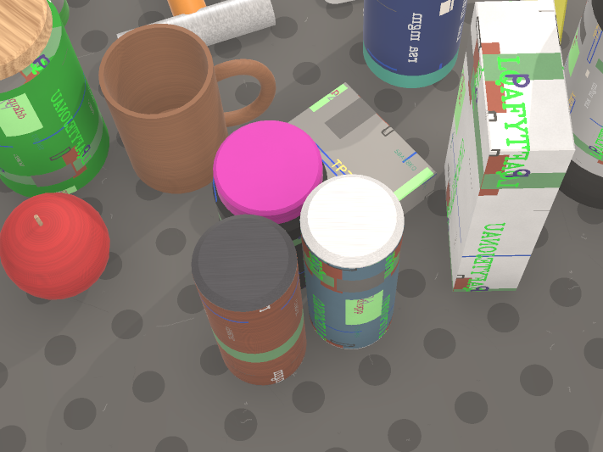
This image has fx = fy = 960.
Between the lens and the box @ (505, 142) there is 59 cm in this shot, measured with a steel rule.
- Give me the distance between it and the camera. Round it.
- 59 cm
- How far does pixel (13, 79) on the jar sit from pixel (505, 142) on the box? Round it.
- 35 cm
